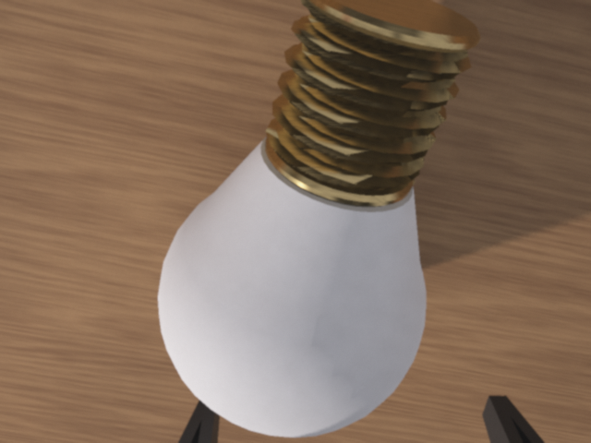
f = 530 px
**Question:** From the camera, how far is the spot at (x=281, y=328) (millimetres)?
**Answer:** around 80 mm

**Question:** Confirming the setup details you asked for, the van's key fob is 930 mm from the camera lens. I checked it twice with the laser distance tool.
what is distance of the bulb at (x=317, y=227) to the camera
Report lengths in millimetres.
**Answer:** around 78 mm

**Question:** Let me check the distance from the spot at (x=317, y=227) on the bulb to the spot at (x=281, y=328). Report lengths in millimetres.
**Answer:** around 16 mm

